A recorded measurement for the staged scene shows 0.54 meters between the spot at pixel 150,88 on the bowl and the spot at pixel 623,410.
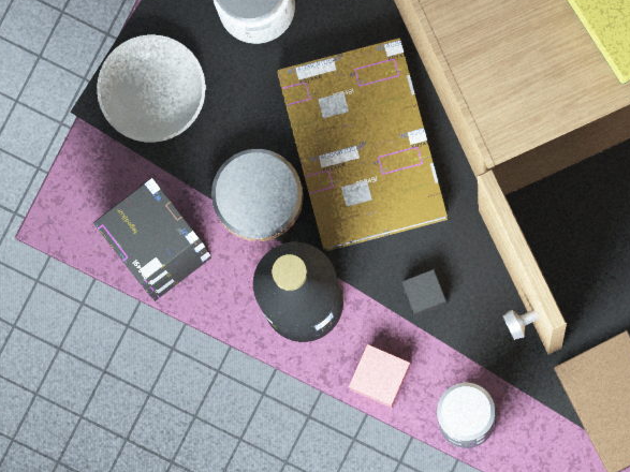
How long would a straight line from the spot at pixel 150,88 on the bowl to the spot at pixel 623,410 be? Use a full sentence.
Measured point to point, the spot at pixel 150,88 on the bowl and the spot at pixel 623,410 are 0.54 meters apart.
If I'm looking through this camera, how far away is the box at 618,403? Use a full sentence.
Measured from the camera, the box at 618,403 is 4.2 meters away.
